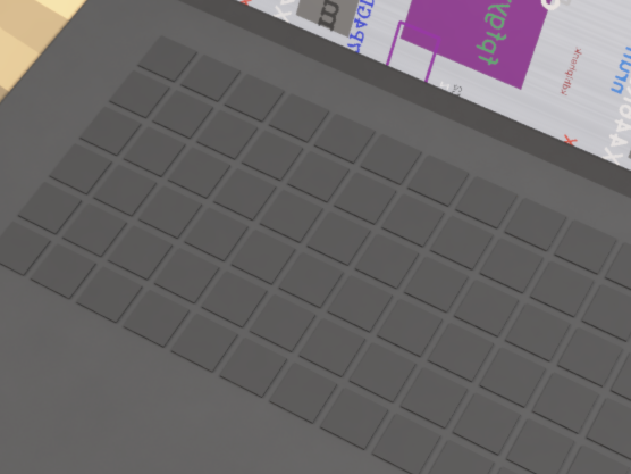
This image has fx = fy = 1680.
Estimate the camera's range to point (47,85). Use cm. 62.2
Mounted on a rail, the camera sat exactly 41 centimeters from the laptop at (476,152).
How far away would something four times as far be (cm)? 164
